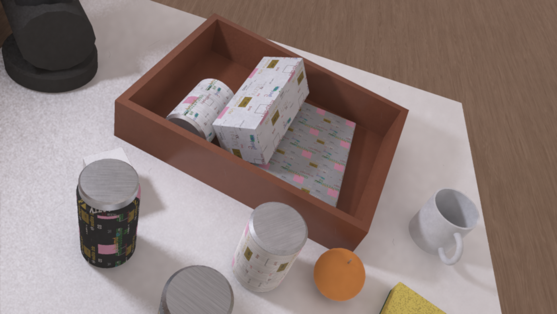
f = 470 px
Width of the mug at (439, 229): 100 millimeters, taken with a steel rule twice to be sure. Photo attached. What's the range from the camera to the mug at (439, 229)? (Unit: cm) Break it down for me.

Actual size = 10.0 cm (given)
Opposite edges: (421, 208), (465, 235)
Size in pixels = √((465 - 421)² + (235 - 208)²) = 52 px
Distance = focal length × actual size / size in pixels = 470 × 10.0 / 52 = 90.4 cm
